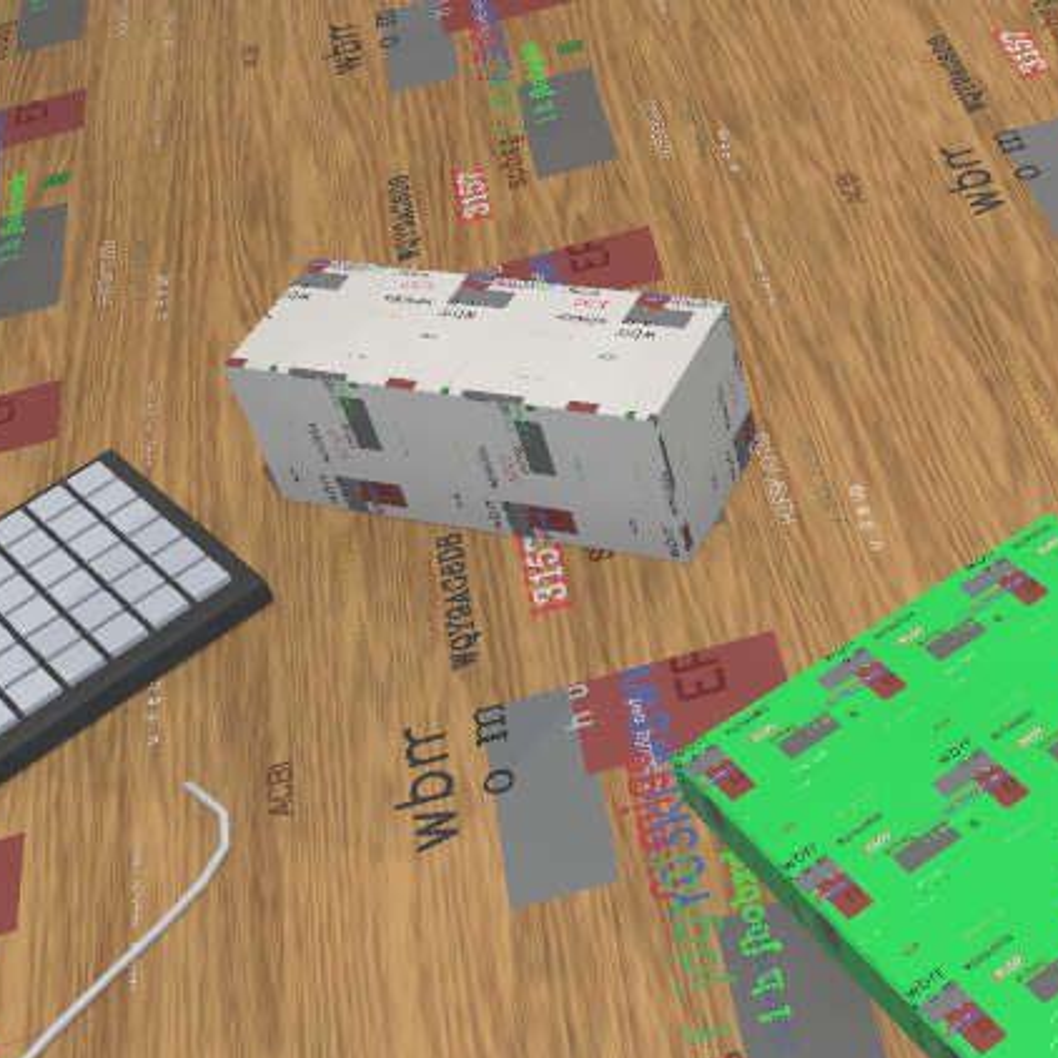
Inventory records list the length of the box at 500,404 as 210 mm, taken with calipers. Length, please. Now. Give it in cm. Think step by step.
Actual size = 21.0 cm (from the question)
Answer: 21.0 cm
